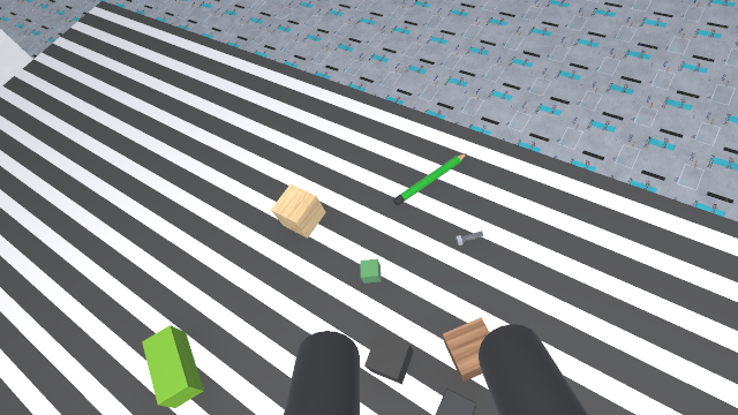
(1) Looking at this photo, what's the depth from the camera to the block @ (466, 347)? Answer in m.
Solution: It's roughly 0.364m from the lens.
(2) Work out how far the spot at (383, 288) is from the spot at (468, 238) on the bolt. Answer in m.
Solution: Around 0.099m.
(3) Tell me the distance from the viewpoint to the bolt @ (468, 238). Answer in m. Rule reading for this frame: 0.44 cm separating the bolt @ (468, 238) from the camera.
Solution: I think there's been a mix-up: it looks like 0.442m, not 0.44 cm.
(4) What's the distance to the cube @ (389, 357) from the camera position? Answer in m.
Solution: Roughly 0.377m from the viewpoint.
